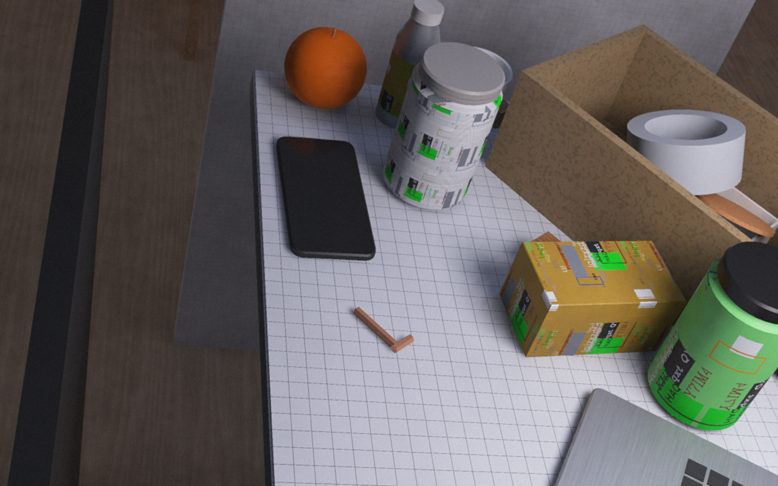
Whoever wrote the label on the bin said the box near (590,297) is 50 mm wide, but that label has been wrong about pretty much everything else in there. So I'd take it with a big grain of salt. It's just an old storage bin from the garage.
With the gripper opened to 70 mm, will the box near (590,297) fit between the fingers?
no
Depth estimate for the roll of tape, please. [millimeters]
987 mm
